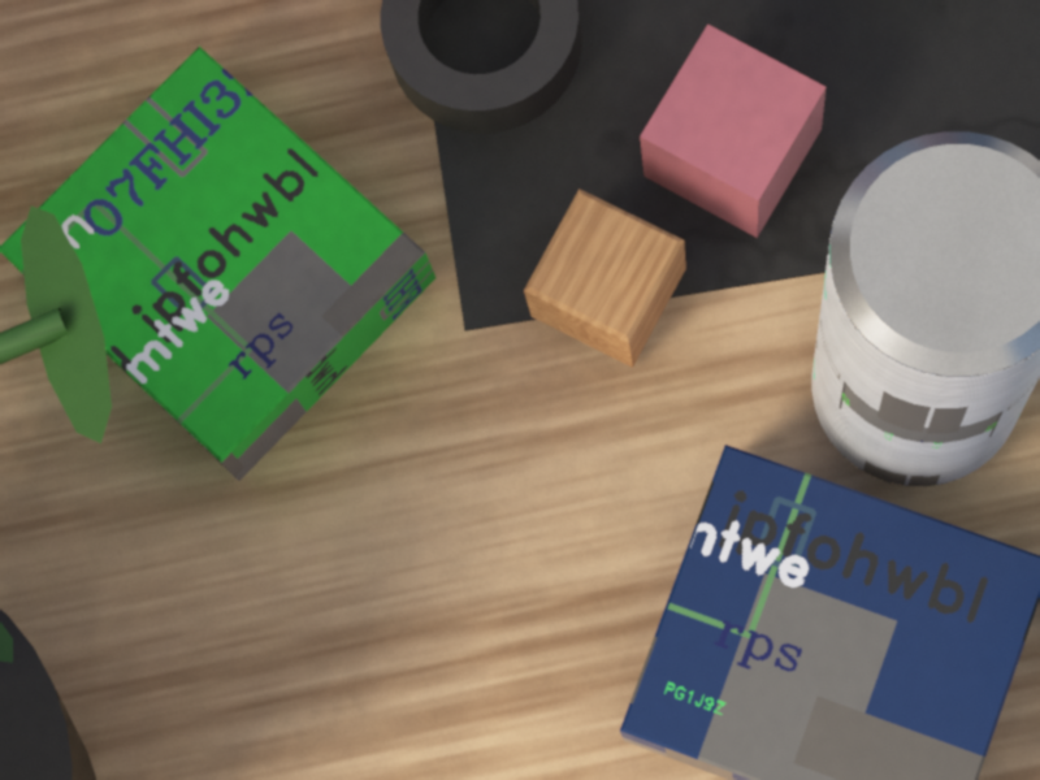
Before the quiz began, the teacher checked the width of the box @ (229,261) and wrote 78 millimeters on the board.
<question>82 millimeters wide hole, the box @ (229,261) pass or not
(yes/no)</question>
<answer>Yes</answer>
